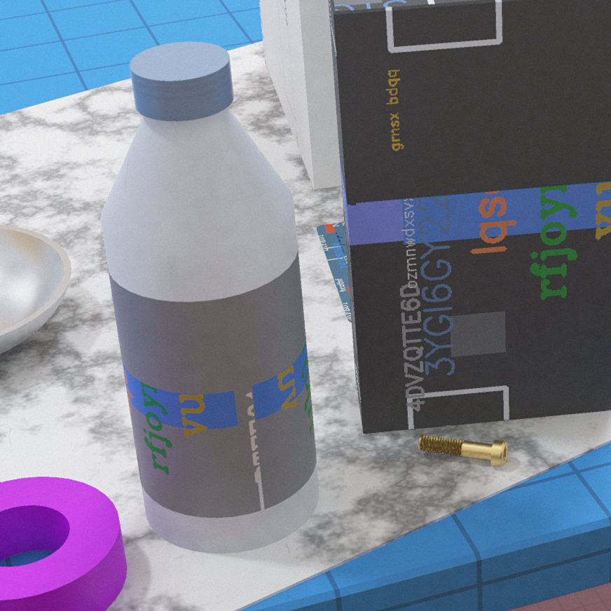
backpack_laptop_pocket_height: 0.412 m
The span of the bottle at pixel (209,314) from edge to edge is 0.059 m.
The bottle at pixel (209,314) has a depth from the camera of 0.533 m.
